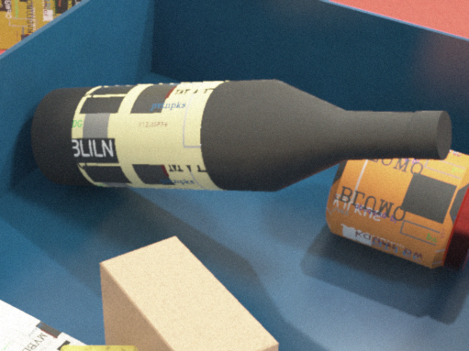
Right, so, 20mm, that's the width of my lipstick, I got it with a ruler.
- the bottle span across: 73mm
